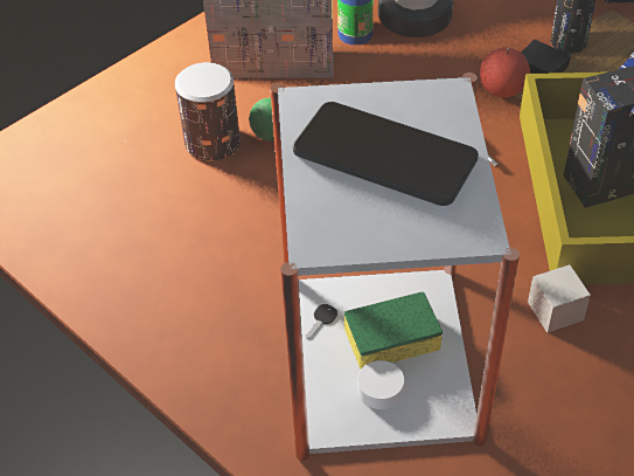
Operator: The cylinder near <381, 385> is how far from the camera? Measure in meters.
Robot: 1.182 meters
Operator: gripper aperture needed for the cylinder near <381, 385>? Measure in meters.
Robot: 0.049 meters
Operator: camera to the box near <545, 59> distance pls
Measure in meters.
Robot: 1.547 meters
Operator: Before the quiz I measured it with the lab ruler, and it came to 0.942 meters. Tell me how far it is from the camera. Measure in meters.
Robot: 0.942 meters
